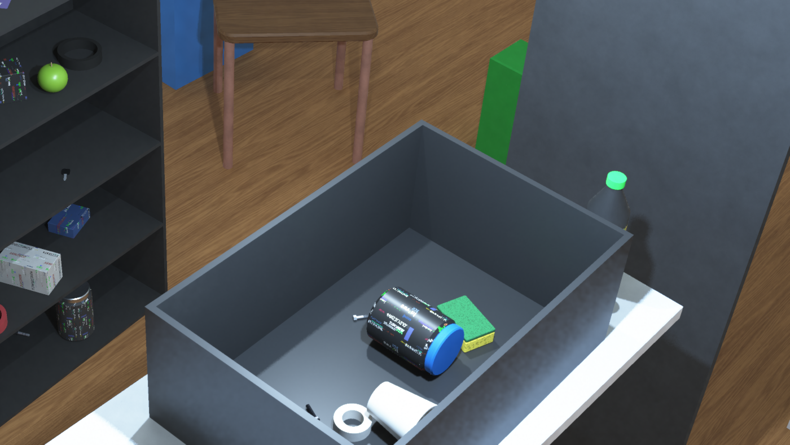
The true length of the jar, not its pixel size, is 15 cm.
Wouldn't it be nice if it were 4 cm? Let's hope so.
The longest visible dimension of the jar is 15 cm.
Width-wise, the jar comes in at 9 cm.
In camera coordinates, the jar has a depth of 196 cm.
